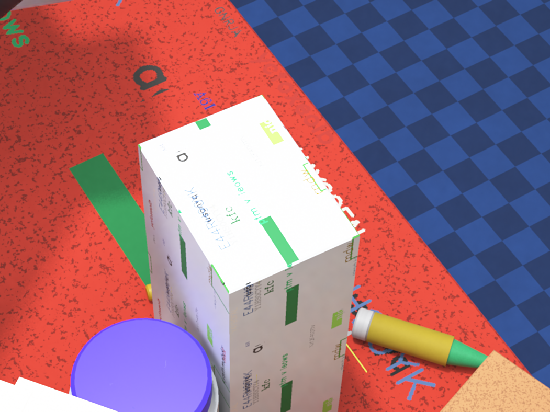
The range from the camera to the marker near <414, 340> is 74 centimetres.
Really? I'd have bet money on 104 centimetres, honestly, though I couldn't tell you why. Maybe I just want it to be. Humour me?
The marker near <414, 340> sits 74 centimetres from the camera.
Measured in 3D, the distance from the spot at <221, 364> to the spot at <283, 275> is 7 centimetres.
